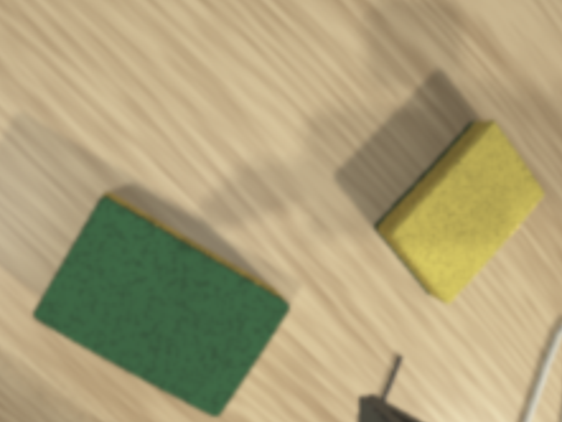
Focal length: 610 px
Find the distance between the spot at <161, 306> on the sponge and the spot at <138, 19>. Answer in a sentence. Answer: Measured point to point, the spot at <161, 306> on the sponge and the spot at <138, 19> are 152 mm apart.
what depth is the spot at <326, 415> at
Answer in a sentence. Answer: Along the camera's viewing axis, the spot at <326, 415> is 359 mm out.
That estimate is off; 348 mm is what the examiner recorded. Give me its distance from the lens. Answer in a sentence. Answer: The range from the camera to the spot at <326, 415> is 348 mm.
